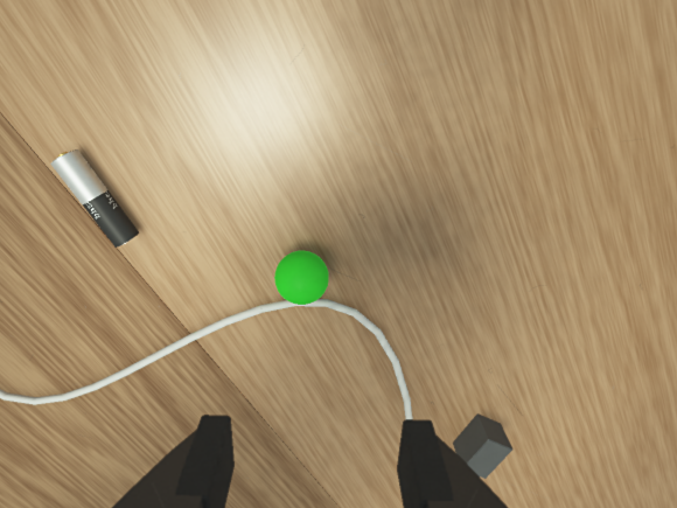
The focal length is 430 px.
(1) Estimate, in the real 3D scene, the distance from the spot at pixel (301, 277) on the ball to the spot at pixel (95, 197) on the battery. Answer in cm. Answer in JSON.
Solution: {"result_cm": 11}
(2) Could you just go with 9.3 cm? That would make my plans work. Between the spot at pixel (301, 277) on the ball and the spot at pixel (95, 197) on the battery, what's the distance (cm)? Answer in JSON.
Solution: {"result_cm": 11}
